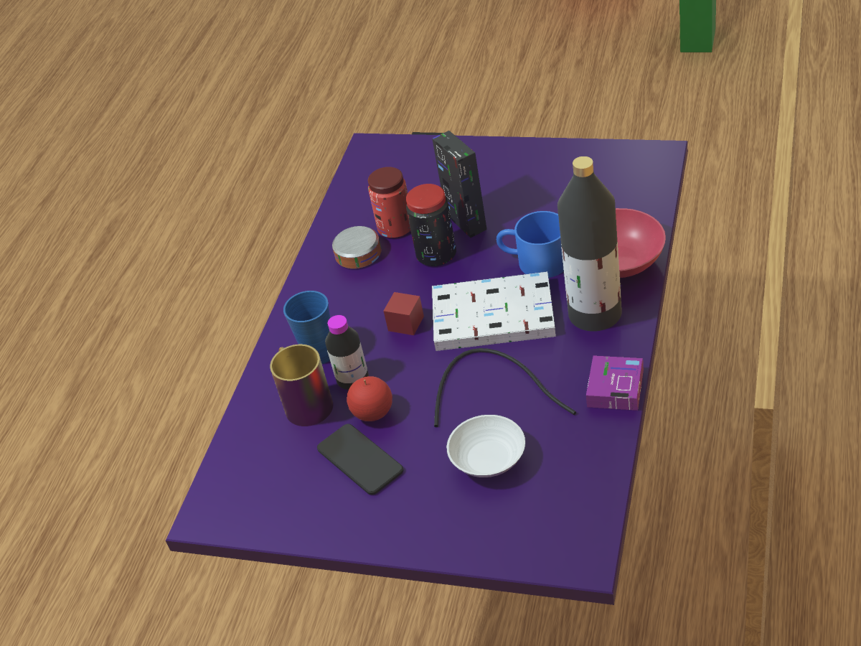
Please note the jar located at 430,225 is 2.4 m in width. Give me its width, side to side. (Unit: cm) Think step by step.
2.4 m can't be right, so I'll go by the picture.
Distance from the camera ≈ 219.7 cm
Edges: (411, 229), (451, 221)
Size in pixels = √((451 - 411)² + (229 - 221)²) = 41 px
Focal length ≈ 1270 px
Real size = distance from the camera · size in pixels / focal length = 219.7 · 41 / 1270 = 7.1 cm
